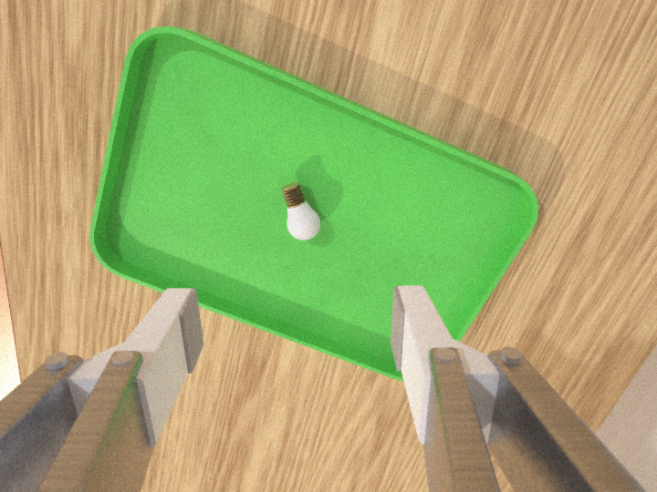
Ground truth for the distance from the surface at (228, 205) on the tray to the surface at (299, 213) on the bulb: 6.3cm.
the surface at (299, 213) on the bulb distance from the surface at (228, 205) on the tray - 6.3cm
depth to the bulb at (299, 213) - 33.8cm
